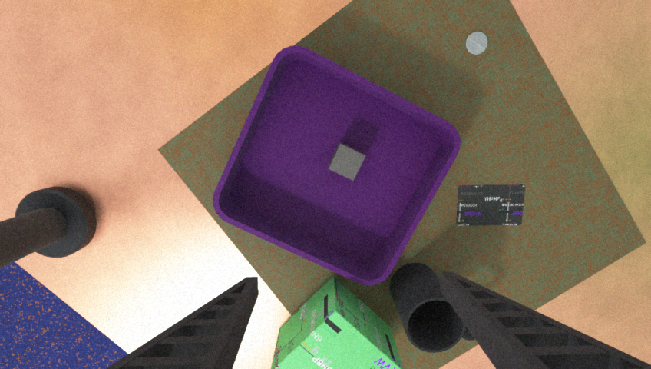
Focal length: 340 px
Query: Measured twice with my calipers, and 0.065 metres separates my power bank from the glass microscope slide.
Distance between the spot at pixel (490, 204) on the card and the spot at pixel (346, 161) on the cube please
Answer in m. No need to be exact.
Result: 0.2
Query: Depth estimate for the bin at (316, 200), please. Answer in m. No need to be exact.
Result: 0.44
